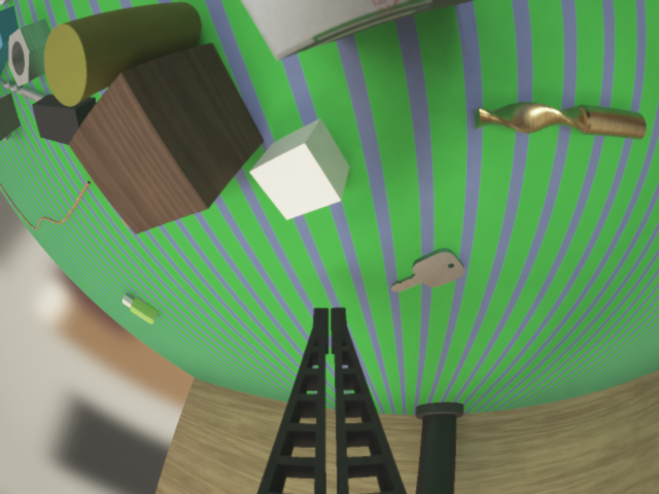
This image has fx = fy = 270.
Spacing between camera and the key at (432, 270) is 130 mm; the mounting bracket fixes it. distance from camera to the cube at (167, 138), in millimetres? 56 millimetres from the camera.
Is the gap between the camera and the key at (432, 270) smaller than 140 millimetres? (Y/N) Y
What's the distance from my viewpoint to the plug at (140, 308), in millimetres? The camera is 250 millimetres from the plug at (140, 308).
